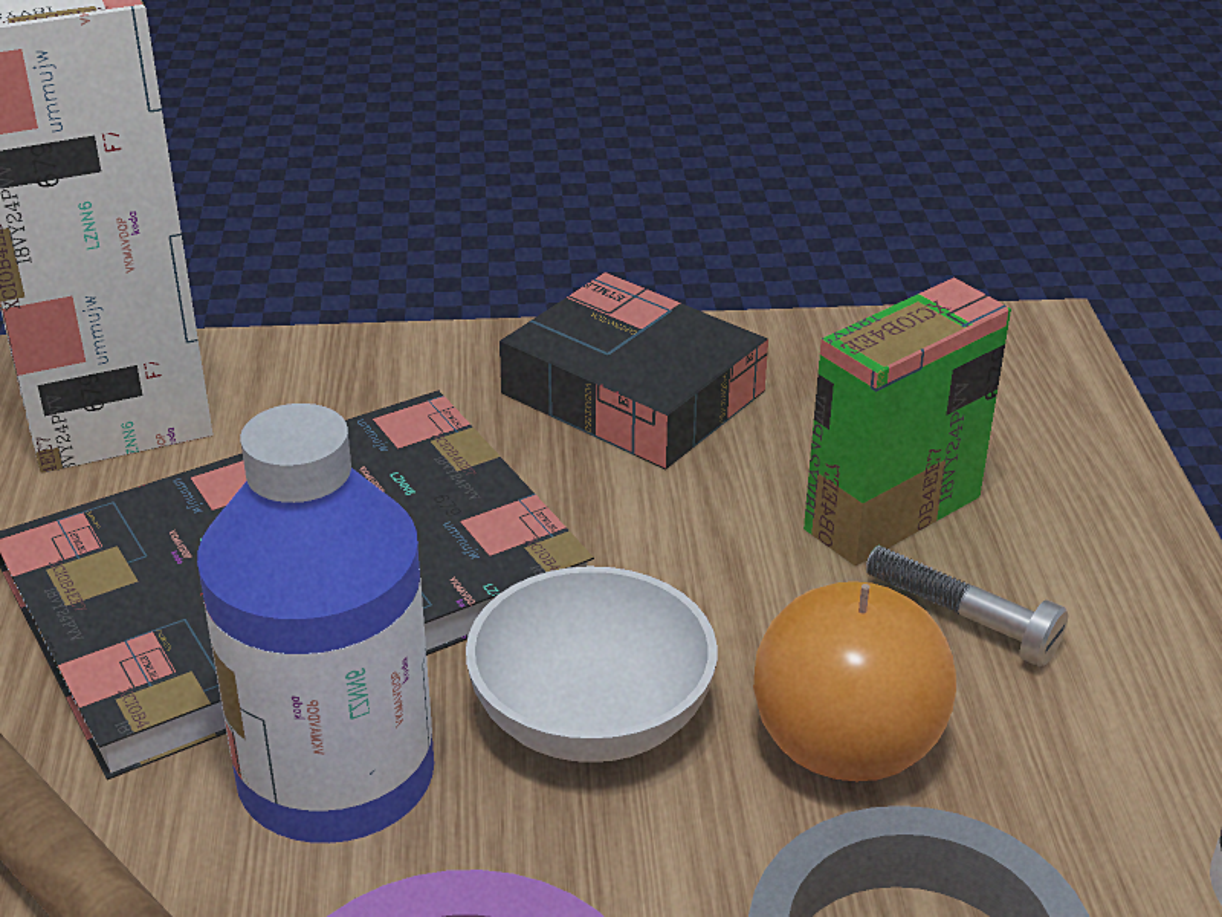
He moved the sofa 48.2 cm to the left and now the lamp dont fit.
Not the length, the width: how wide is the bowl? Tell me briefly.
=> Something like 8.1 cm.
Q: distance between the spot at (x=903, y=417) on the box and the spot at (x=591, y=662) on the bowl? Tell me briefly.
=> About 14.2 cm, straight-line.
